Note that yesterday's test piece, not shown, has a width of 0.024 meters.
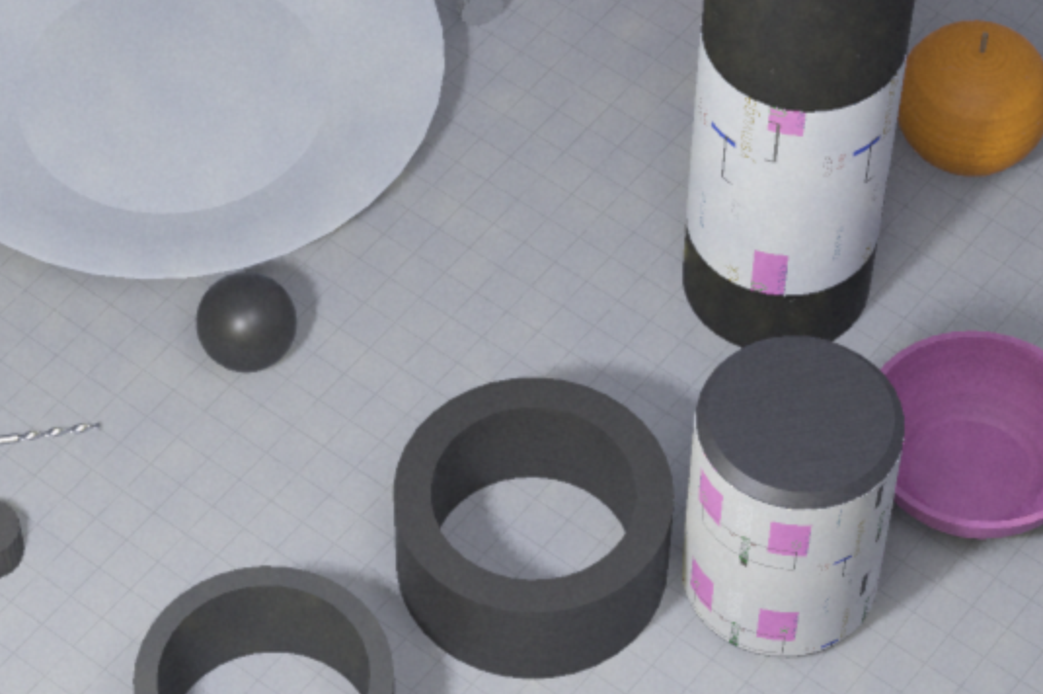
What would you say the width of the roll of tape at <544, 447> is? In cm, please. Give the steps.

Distance from the camera ~ 122.7 cm
Opposite edges: (394, 528), (671, 528)
Size in the image = 671 - 394 = 277 px
Focal length ~ 3350 px
Actual size = distance from the camera * size in the image / focal length = 122.7 * 277 / 3350 = 10.1 cm
